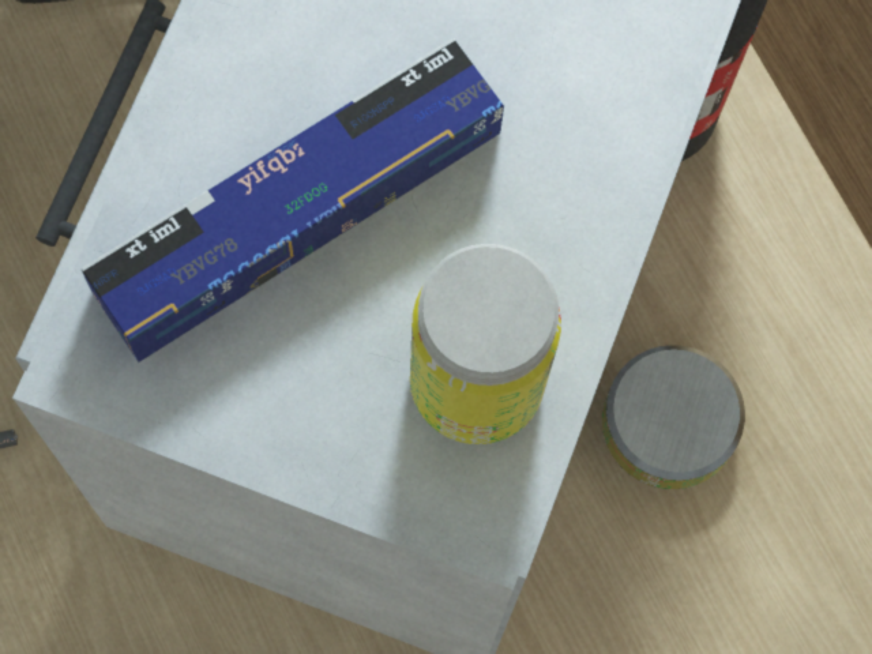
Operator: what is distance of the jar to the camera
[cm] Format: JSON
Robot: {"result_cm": 80.1}
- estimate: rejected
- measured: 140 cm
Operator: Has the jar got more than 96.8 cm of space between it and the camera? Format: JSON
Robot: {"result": true}
